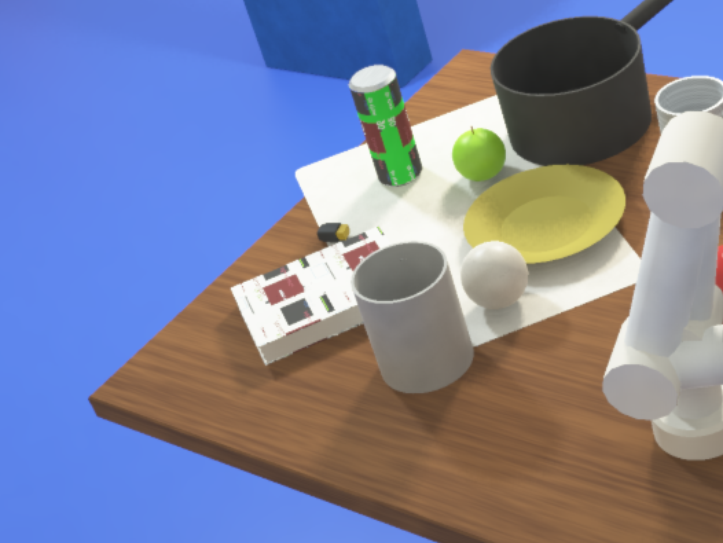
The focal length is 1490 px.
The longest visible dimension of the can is 0.5 ft.
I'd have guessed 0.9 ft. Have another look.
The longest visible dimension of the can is 0.5 ft.
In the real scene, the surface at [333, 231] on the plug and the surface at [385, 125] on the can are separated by 0.4 ft, point to point.
